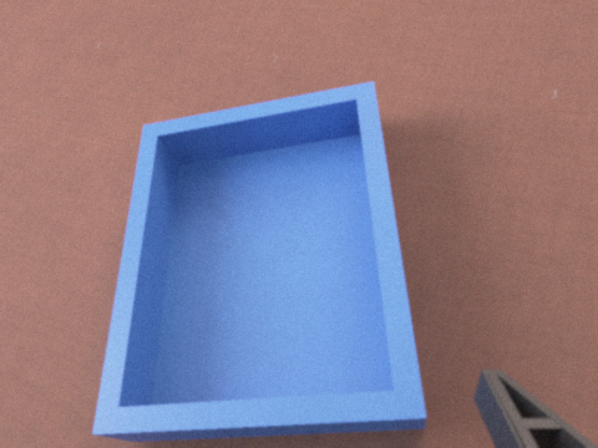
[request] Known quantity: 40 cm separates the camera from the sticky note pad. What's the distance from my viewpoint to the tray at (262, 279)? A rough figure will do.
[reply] 18 cm
